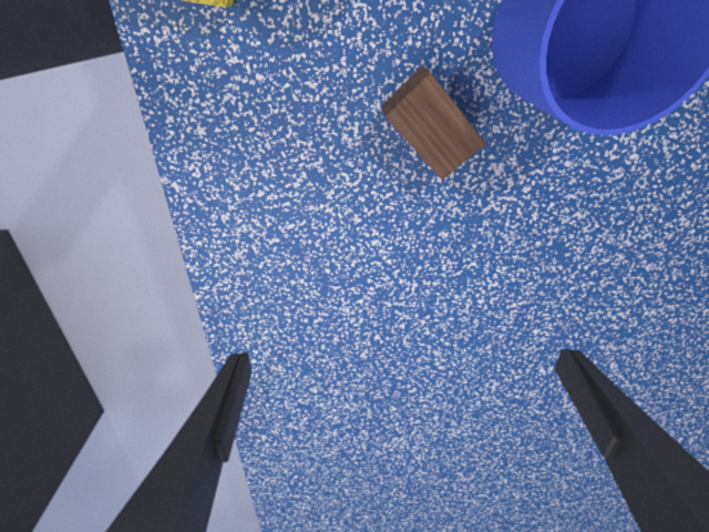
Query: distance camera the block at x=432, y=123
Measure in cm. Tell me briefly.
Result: 26.4cm or so.
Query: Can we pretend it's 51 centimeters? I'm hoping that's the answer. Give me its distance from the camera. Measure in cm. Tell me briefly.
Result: Around 26.4cm.
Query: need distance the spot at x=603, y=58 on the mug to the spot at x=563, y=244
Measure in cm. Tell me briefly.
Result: ~14.5cm
